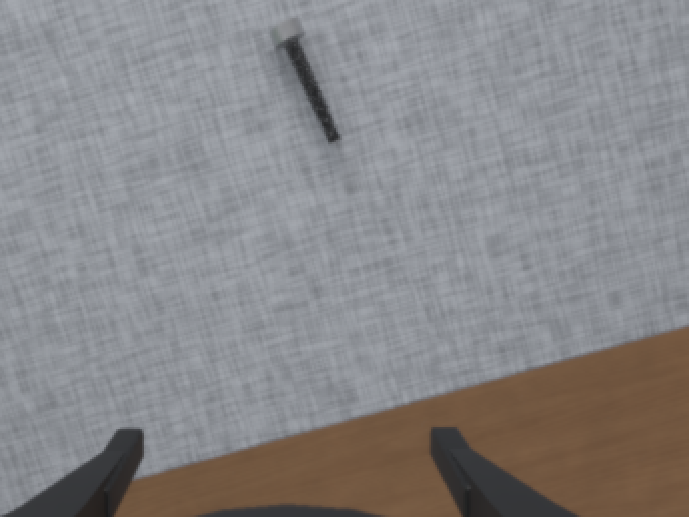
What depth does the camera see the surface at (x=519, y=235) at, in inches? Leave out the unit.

11.9

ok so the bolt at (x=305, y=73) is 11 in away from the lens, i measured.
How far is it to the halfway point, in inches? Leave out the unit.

5.5

